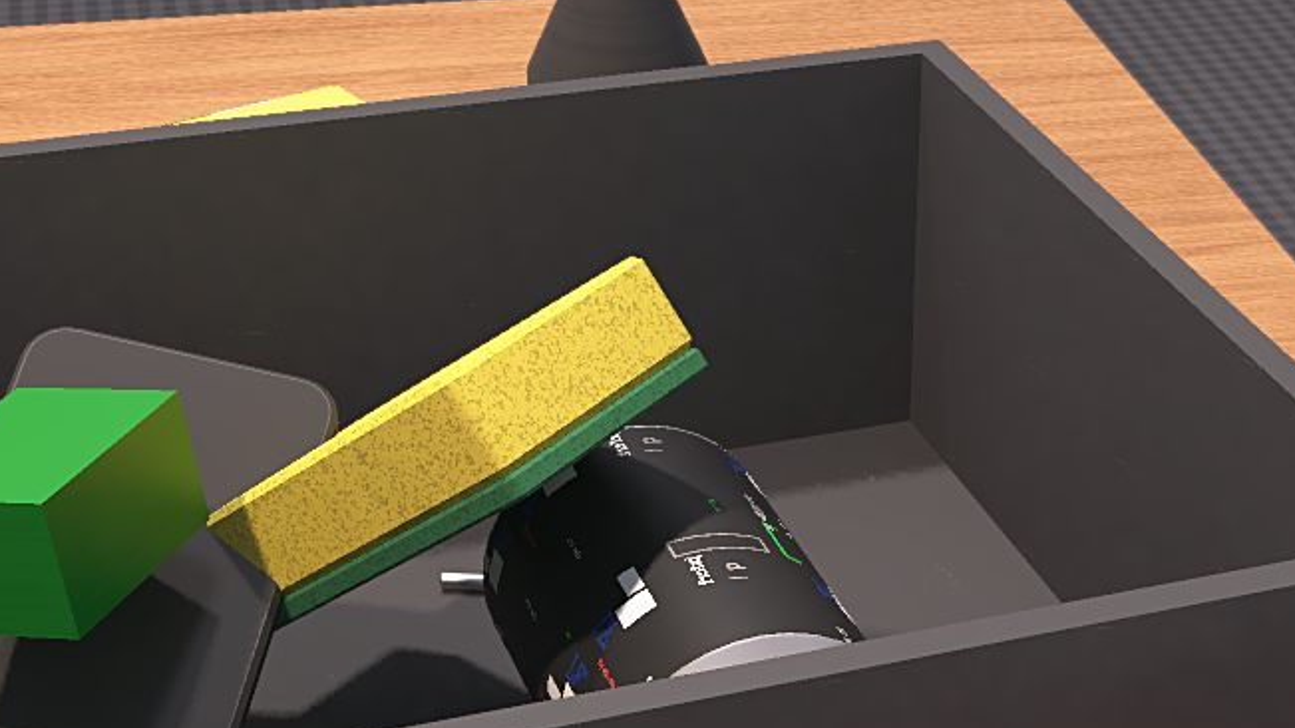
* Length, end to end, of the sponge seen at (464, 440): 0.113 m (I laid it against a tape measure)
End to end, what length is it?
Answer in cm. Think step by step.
Physical size: about 11.3 cm (given)
No estimate is needed, so the answer is 11.3 cm.
